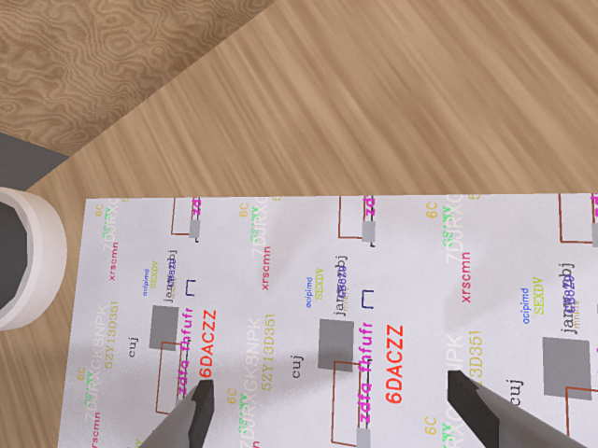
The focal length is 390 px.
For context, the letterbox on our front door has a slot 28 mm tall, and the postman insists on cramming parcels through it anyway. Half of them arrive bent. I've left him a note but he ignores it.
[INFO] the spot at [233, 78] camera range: 227 mm
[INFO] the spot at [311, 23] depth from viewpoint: 218 mm
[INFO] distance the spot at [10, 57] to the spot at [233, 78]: 445 mm
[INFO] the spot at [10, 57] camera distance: 499 mm
